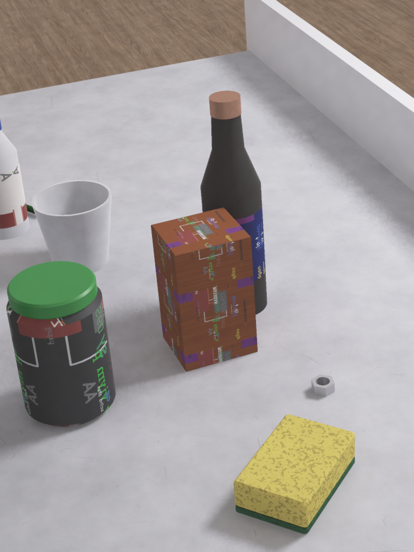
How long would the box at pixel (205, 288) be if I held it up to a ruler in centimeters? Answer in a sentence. The overall length of the box at pixel (205, 288) works out to 14.6cm.
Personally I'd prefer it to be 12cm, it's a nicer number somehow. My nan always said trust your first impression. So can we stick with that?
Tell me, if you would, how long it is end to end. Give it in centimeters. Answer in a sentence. The overall length of the box at pixel (205, 288) works out to 14.6cm.
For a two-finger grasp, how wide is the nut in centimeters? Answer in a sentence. Measured across, the nut comes to 2.1cm.
